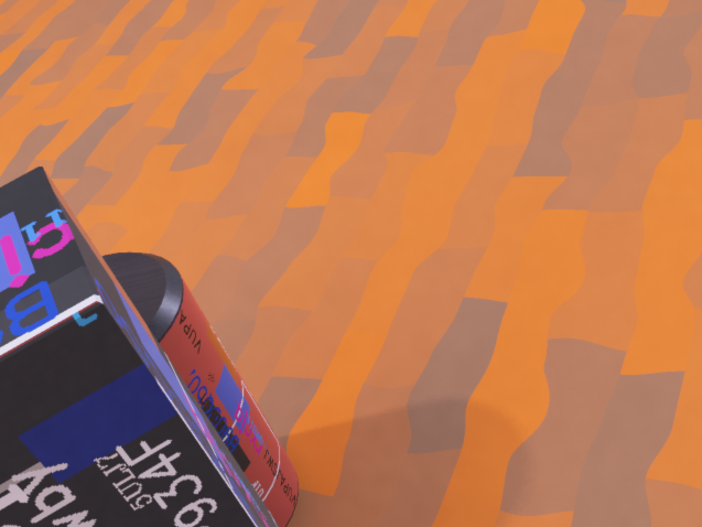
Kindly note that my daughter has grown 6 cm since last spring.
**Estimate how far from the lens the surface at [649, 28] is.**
57.2 cm

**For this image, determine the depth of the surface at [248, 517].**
23 cm

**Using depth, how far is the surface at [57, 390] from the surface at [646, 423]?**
25.4 cm

